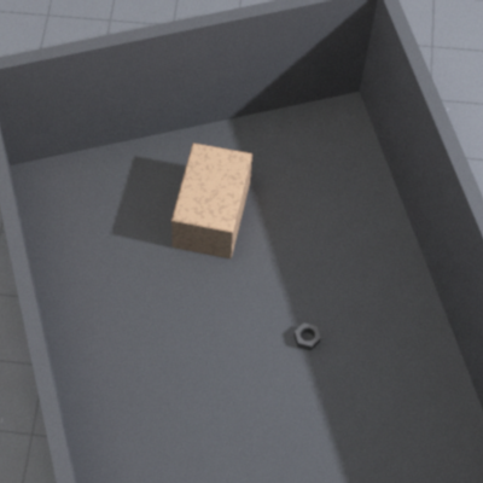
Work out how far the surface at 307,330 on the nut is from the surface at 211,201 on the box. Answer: 0.114 metres.
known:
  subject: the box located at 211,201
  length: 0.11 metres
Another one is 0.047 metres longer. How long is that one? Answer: 0.157 metres.
